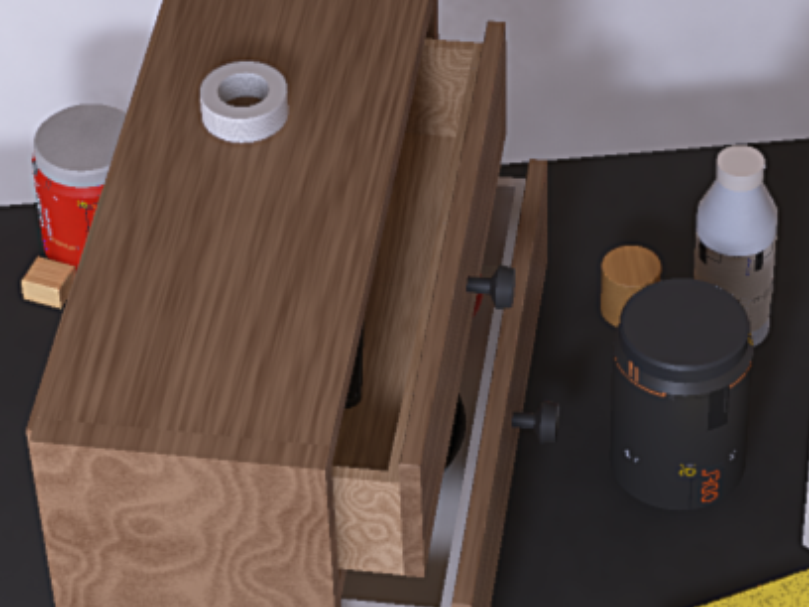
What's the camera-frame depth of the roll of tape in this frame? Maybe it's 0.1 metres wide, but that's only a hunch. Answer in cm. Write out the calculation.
True span ≈ 5.2 cm
Edge pixels: (201, 102), (286, 102)
Span in the image = 286 − 201 = 85 px
Focal length ≈ 3090 px
Depth = focal length × true span ÷ span in the image = 3090 × 5.2 ÷ 85 = 189.0 cm
